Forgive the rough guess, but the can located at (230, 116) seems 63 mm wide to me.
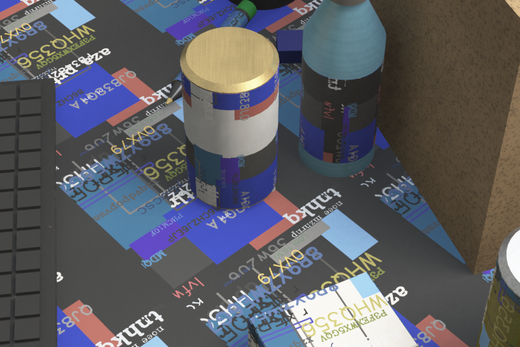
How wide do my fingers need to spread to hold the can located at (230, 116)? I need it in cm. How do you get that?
Distance from the camera ≈ 80.0 cm
Edge pixels: (183, 118), (278, 118)
Apparent size = 278 - 183 = 95 px
Focal length ≈ 1170 px
Real size = distance from the camera × apparent size / focal length = 80.0 × 95 / 1170 = 6.5 cm
